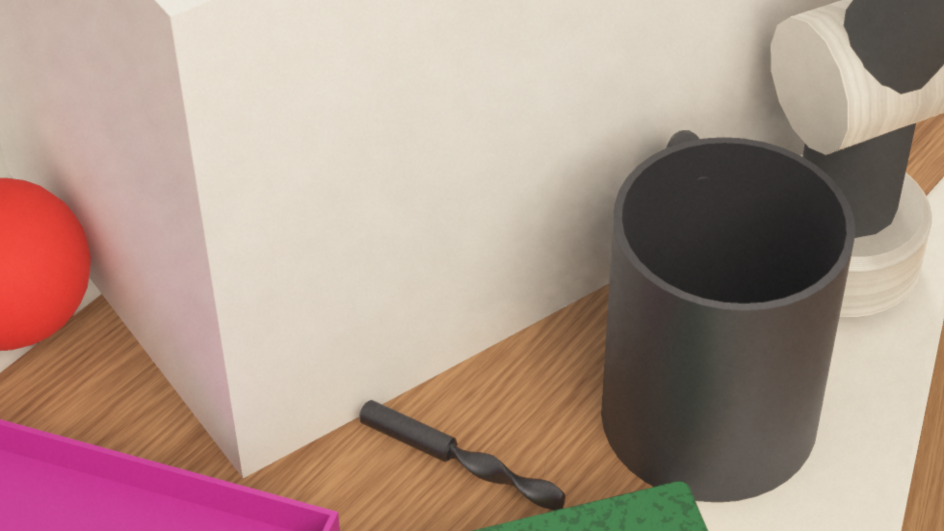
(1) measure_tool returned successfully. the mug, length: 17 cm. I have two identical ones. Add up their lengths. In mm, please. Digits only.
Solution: 340
